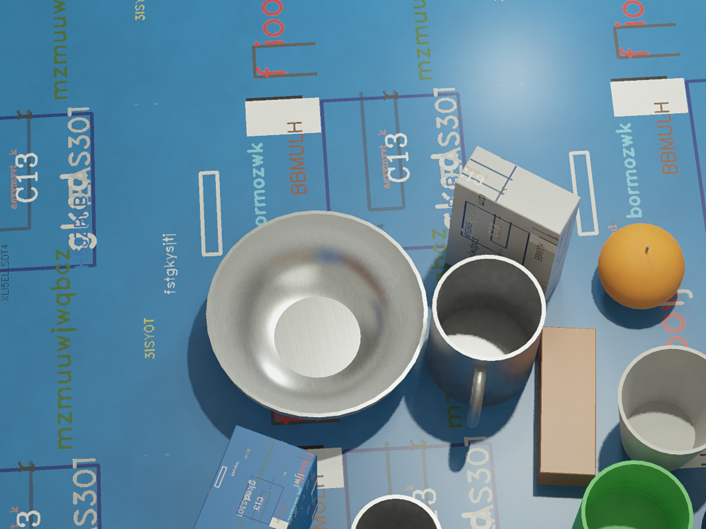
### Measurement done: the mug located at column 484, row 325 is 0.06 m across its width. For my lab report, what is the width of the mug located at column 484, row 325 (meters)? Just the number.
0.06

